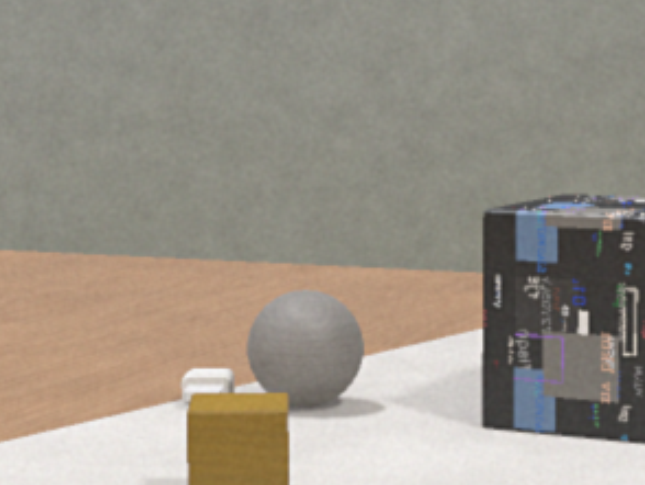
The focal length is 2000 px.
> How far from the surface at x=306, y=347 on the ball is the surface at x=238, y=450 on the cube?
They're about 0.131 m apart.
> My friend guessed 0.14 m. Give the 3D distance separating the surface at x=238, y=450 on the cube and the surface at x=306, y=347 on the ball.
It's about 0.131 m.
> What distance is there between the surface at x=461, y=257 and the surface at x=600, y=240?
Somewhere around 3.507 m.
